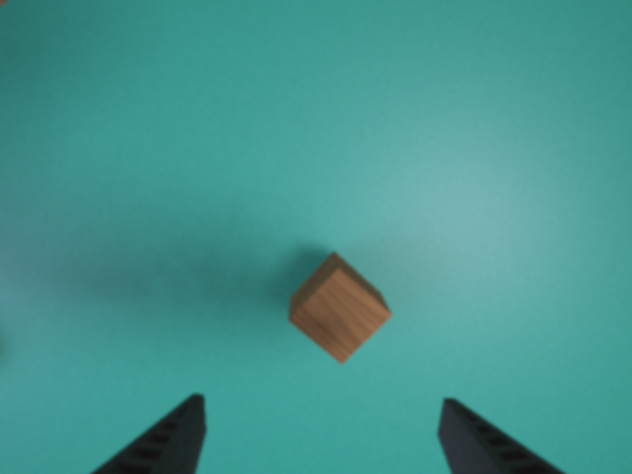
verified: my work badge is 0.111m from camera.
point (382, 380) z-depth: 0.232m
